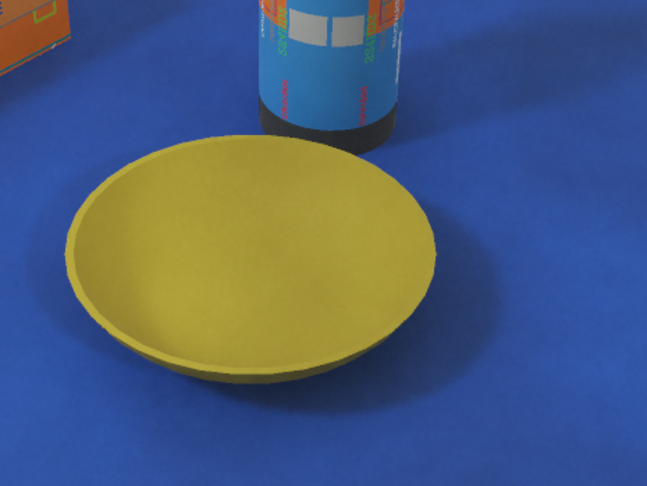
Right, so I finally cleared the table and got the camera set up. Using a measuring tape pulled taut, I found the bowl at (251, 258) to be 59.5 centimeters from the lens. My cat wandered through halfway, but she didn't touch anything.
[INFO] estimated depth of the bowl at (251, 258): 59.5 centimeters
